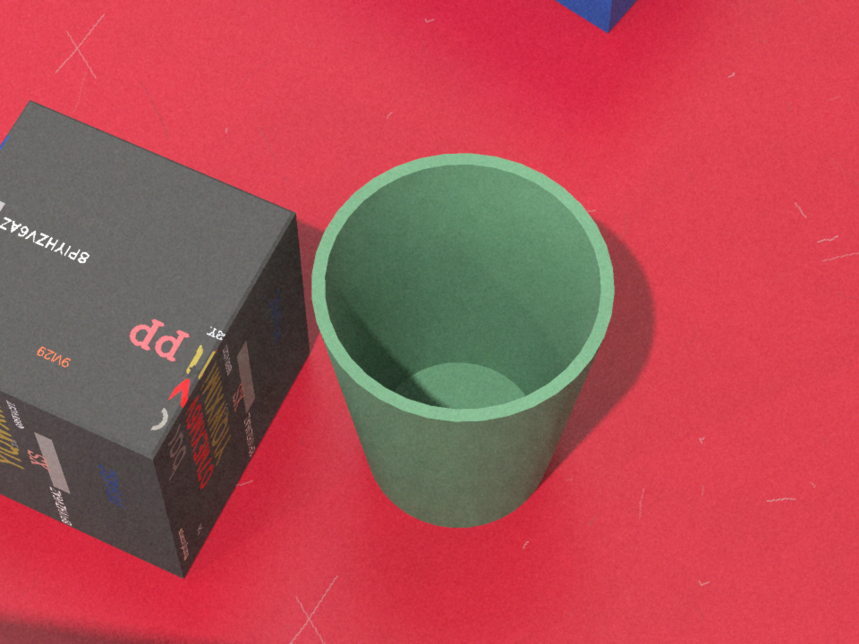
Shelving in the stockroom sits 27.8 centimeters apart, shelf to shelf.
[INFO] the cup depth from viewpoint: 60.2 centimeters.
